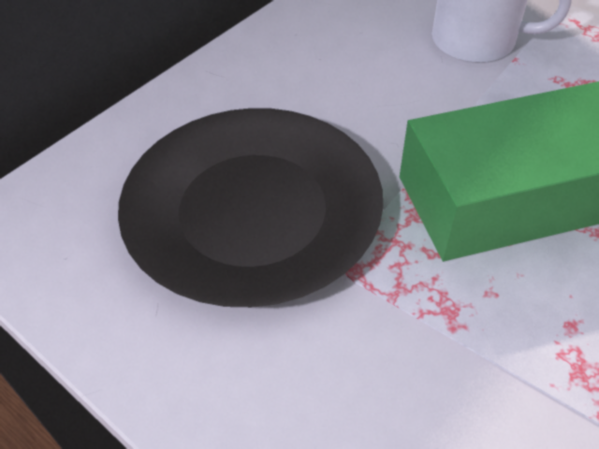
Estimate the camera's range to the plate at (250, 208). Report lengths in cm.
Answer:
Approximately 48.7 centimeters.
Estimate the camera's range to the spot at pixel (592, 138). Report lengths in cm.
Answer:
Approximately 44.7 centimeters.
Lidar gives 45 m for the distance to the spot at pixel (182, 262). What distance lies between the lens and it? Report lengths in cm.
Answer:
Roughly 44.8 centimeters. The 45 m figure must have the wrong number or unit.
